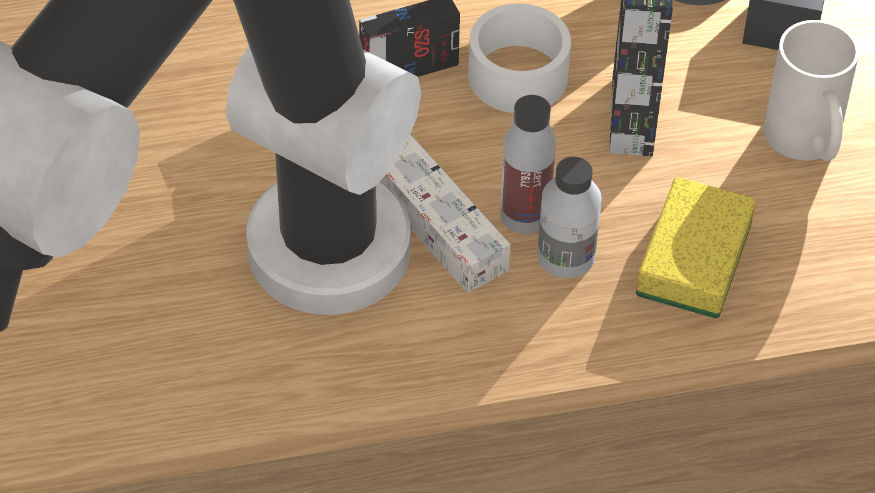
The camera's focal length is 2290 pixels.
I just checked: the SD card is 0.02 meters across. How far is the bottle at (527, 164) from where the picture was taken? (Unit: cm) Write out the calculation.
Real size ≈ 4.3 cm
Edge pixels: (503, 162), (553, 165)
Size in the image = sqrt((553 - 503)^2 + (165 - 162)^2) = 50 px
Distance from the camera = focal length * real size / size in the image = 2290 * 4.3 / 50 = 196.9 cm
